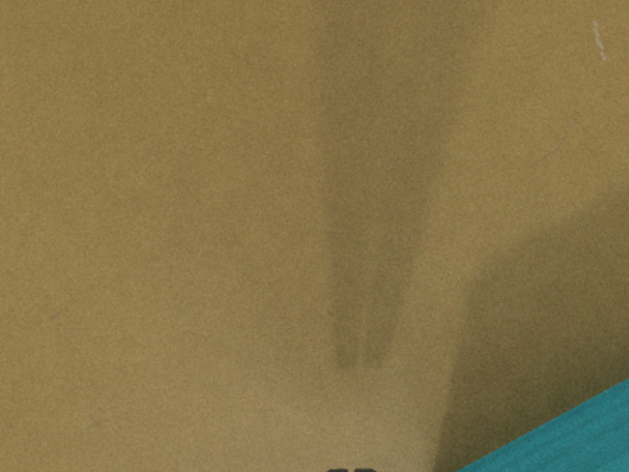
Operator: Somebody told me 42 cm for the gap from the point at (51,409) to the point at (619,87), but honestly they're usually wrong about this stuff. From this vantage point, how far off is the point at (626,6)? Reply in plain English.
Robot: It's about 9 cm away.
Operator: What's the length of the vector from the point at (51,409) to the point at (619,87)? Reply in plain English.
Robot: ~10.6 cm
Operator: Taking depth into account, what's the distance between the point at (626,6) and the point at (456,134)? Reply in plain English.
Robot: approx 2.9 cm
